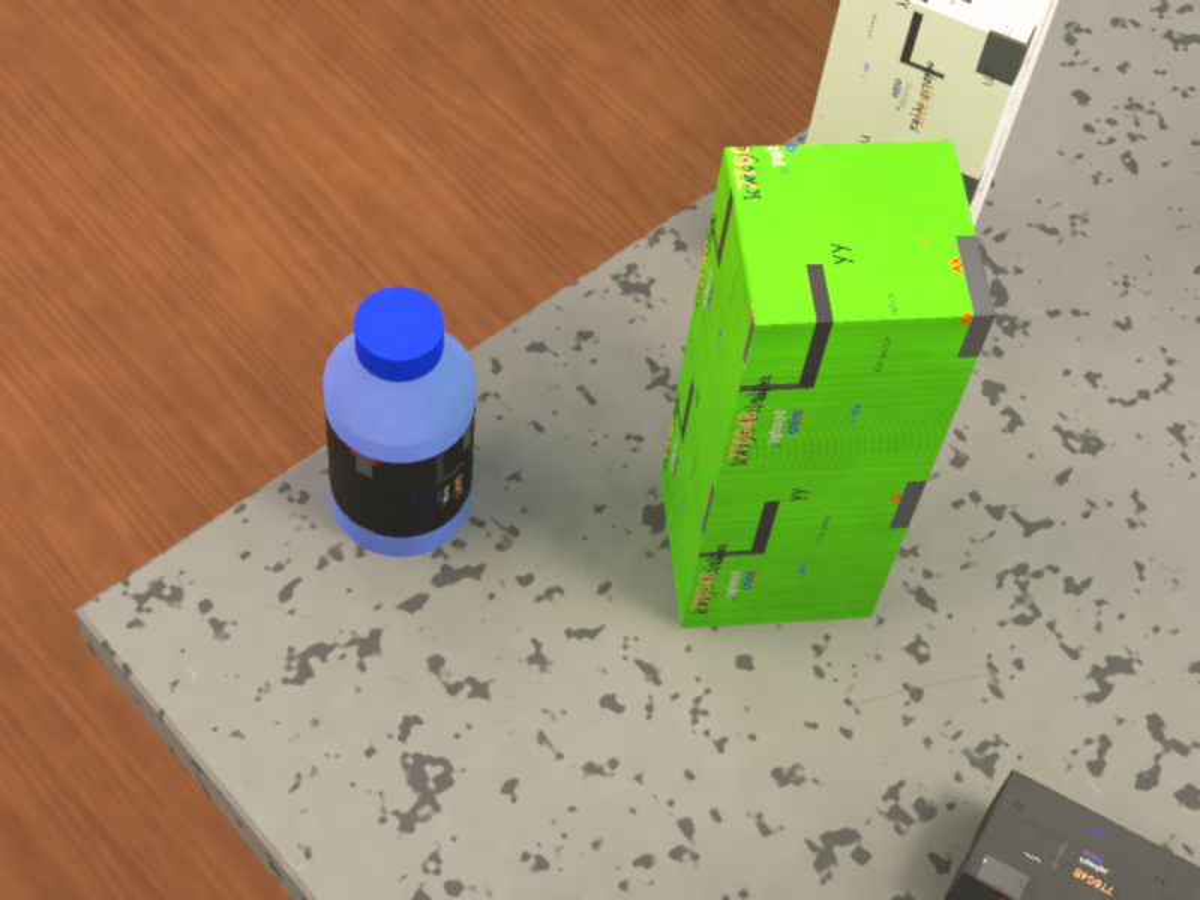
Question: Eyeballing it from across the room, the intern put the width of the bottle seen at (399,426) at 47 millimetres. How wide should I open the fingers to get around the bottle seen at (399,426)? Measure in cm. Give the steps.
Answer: Distance from the camera ≈ 71.9 cm
Edge pixels: (326, 421), (474, 421)
Apparent size = 474 - 326 = 148 px
Focal length ≈ 2070 px
True size = distance from the camera · apparent size / focal length = 71.9 · 148 / 2070 = 5.1 cm
